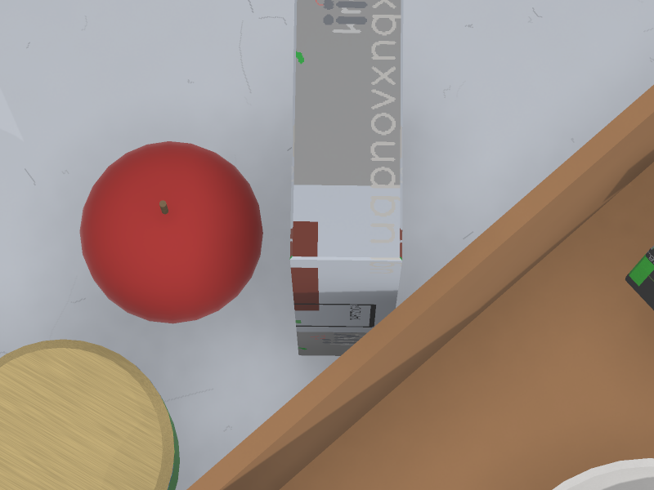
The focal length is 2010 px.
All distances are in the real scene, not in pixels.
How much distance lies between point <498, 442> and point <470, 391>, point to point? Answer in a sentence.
Measured in 3D, the distance from point <498, 442> to point <470, 391> is 0.022 m.
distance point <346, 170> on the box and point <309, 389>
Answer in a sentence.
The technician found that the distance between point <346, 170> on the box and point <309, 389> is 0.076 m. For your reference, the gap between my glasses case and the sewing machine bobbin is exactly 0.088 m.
From point <346, 170> on the box to point <309, 389> it is 0.076 m.
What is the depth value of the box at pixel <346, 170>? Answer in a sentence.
The box at pixel <346, 170> sits 0.631 m from the camera.
